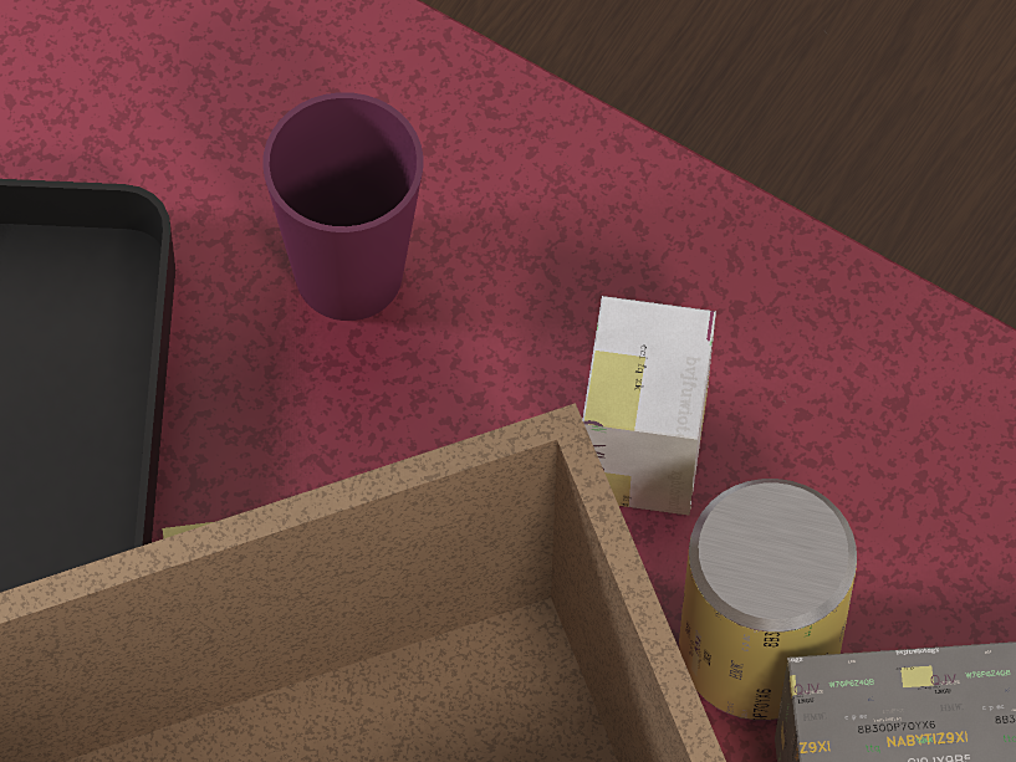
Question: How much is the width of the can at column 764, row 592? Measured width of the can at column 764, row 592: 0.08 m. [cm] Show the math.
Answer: Real size = 8.0 cm (your figure)
There's nothing to calculate: the width is 8.0 cm.
